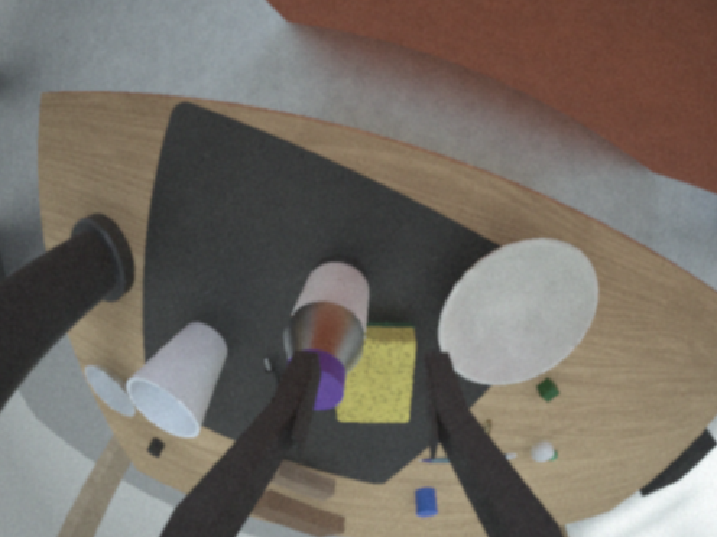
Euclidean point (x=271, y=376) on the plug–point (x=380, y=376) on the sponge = 107 millimetres
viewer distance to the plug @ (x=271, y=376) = 275 millimetres
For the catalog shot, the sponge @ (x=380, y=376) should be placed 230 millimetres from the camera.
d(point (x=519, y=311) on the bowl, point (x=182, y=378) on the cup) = 274 millimetres
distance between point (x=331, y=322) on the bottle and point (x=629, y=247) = 262 millimetres
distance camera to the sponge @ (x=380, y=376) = 240 millimetres
